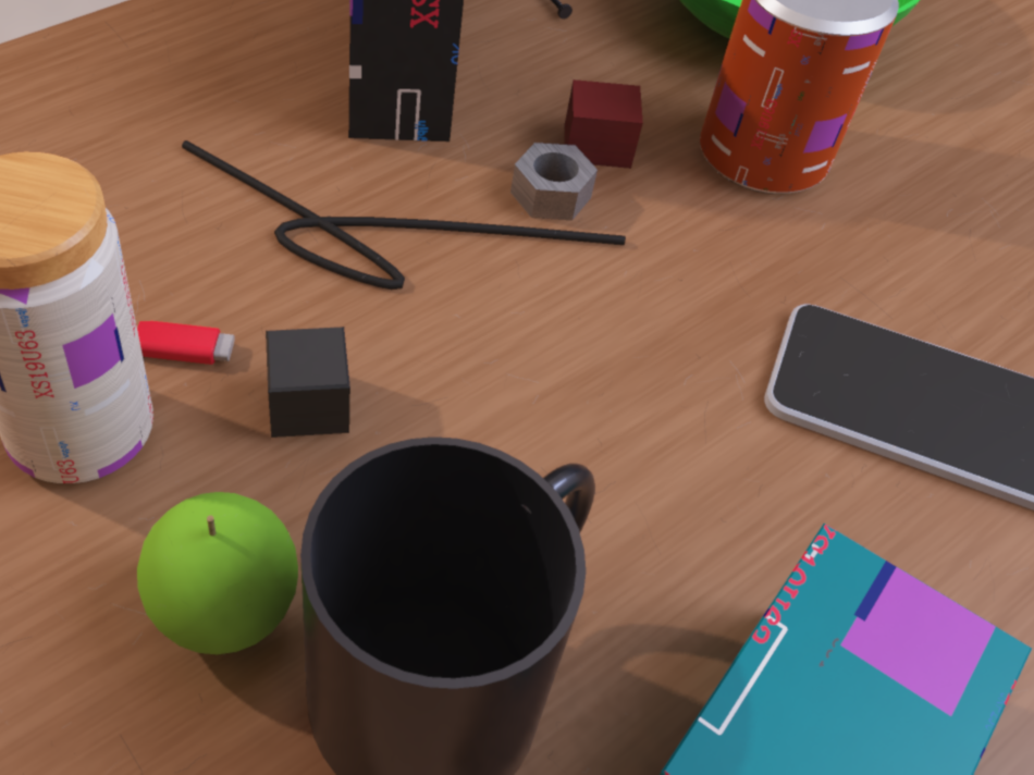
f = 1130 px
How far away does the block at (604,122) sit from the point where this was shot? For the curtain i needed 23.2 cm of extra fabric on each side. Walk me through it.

Real span ≈ 4.1 cm
Edges: (565, 120), (641, 127)
Span in pixels = sqrt((641 - 565)^2 + (127 - 120)^2) = 76 px
Depth = focal length * real span / span in pixels = 1130 * 4.1 / 76 = 61.0 cm
